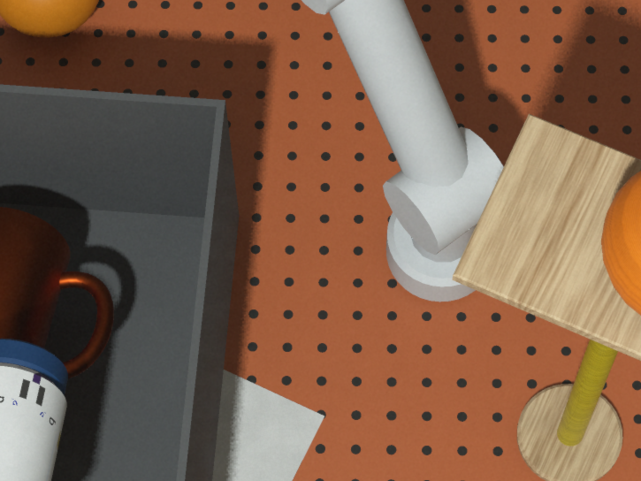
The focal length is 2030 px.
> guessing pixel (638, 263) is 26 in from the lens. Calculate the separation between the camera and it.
Approx. 35 in
